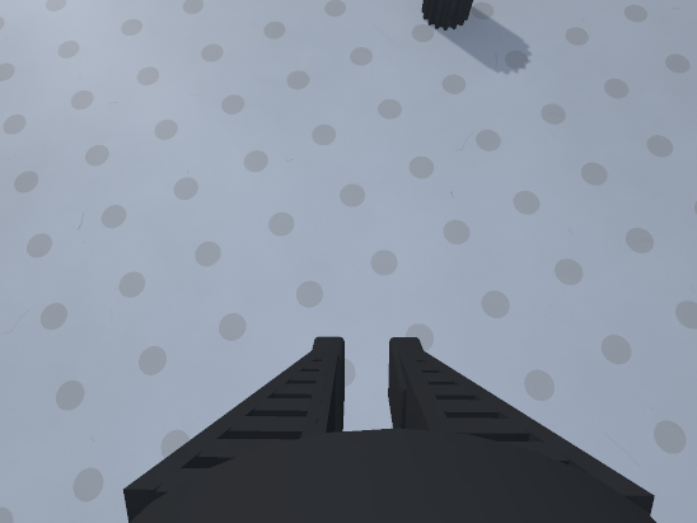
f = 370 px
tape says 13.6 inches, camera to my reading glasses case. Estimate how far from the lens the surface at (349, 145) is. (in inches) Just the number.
7.7
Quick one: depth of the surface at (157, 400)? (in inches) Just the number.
6.4
